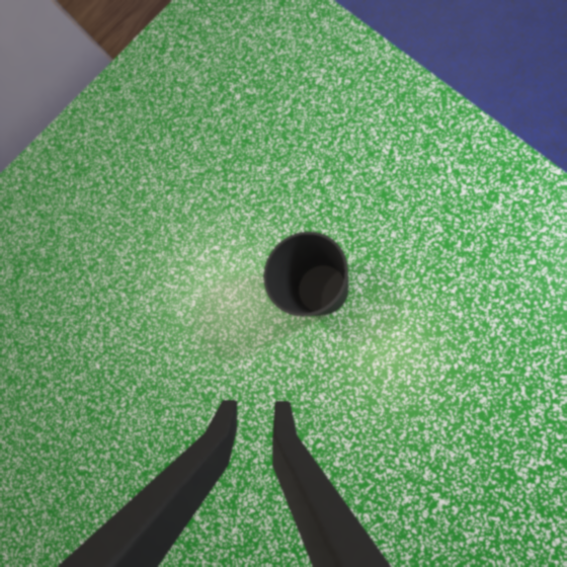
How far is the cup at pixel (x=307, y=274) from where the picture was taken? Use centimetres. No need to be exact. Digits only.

49

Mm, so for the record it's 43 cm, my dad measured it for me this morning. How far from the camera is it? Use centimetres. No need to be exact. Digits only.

43

